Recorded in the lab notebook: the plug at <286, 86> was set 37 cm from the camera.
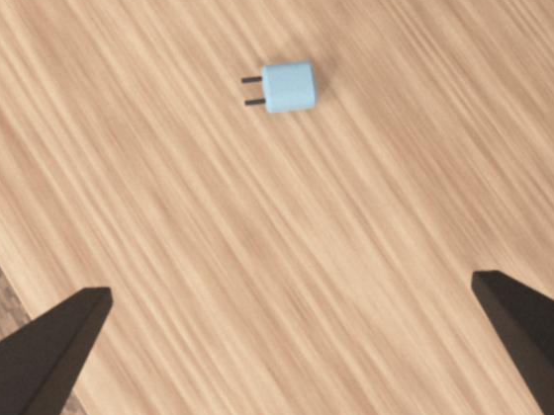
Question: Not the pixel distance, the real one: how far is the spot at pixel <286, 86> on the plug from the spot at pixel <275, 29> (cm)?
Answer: 6.7

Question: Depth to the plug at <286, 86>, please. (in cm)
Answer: 37

